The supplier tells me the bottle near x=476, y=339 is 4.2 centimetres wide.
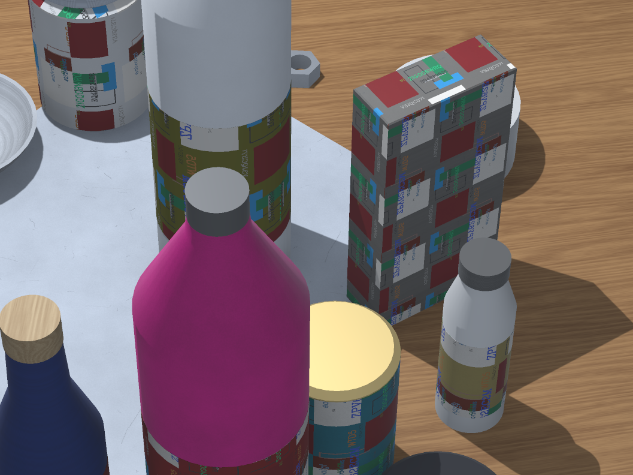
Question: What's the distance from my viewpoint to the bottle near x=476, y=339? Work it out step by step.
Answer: Physical span = 4.2 cm, as given
Edge pixels: (441, 330), (512, 339)
Span in pixels = √((512 − 441)² + (339 − 330)²) = 72 px
Focal length ≈ 1930 px
Distance = focal length × physical span / span in pixels = 1930 × 4.2 / 72 = 112.6 cm
